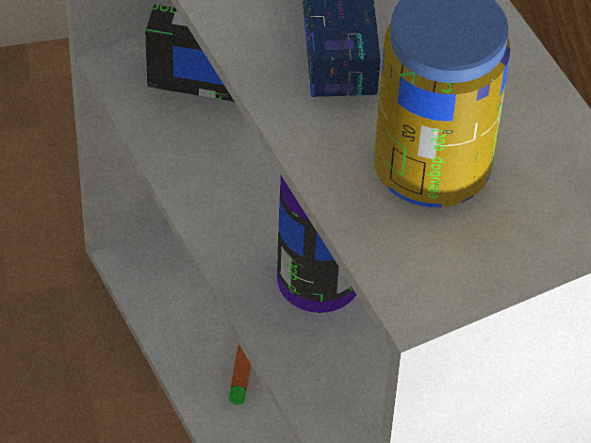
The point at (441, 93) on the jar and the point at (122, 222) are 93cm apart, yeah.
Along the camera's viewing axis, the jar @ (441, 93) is 161cm out.
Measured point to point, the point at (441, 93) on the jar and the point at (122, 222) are 93cm apart.
